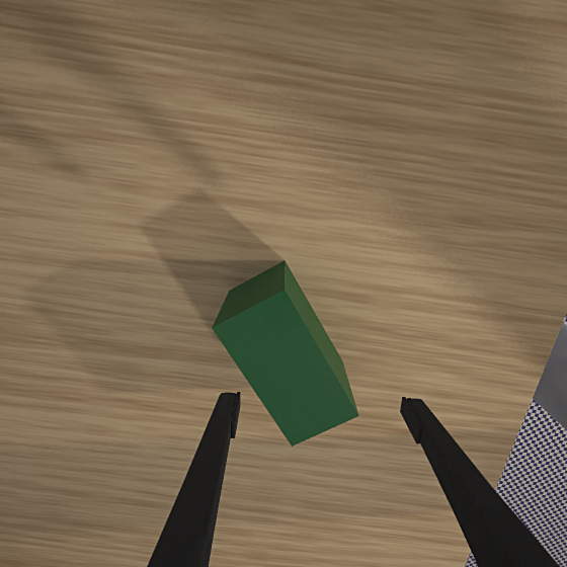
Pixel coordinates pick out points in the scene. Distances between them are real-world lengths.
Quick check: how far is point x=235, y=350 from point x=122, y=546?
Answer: ~0.254 meters.
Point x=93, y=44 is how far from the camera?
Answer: ~0.196 meters.
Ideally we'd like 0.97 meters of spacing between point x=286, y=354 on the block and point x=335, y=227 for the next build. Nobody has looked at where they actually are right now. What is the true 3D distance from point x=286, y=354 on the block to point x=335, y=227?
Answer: ~0.088 meters.
